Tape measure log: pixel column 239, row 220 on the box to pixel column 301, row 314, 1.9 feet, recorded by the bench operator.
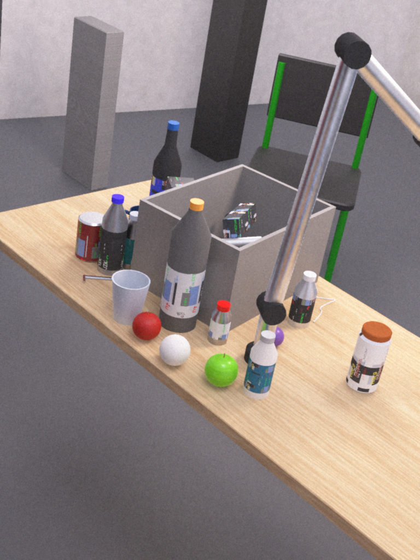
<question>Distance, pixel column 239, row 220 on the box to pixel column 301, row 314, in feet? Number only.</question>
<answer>1.9</answer>
